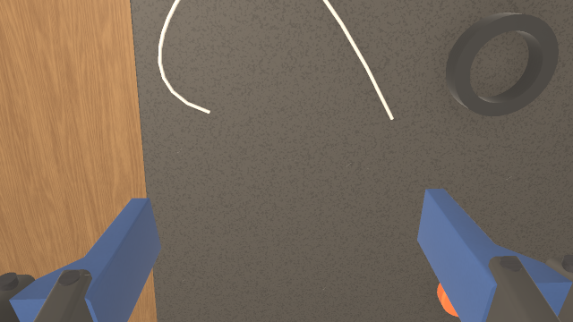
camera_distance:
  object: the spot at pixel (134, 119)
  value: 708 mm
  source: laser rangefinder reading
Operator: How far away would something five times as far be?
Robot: 3540 mm.
